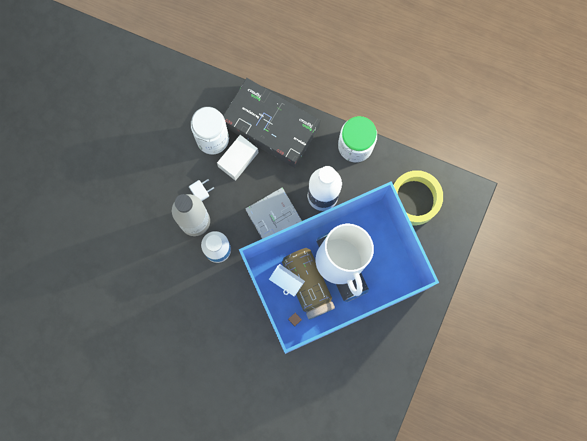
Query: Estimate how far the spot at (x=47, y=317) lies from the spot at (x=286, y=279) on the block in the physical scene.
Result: about 0.47 m
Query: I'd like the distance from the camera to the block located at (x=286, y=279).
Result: about 1.95 m
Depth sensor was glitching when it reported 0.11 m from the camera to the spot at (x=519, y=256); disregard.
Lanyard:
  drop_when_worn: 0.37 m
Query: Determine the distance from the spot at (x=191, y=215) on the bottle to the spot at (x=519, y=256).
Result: about 1.24 m
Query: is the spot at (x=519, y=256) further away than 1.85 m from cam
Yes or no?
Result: yes
